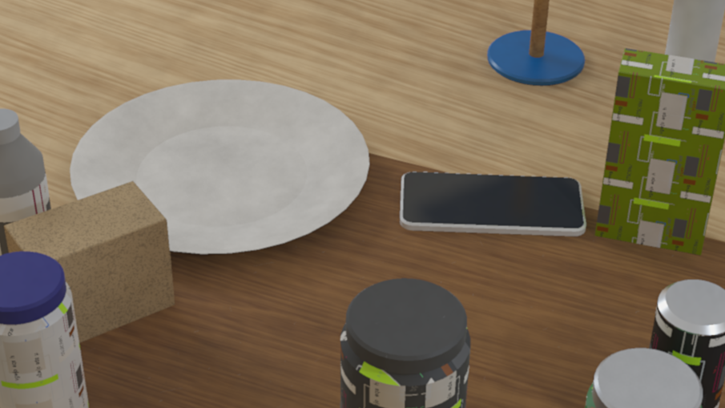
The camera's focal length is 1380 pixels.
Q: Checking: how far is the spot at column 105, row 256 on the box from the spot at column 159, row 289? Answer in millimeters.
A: 65 mm
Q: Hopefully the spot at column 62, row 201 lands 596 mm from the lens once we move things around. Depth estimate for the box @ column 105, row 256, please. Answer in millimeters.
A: 1019 mm
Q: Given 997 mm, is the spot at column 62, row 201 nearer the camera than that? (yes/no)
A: No
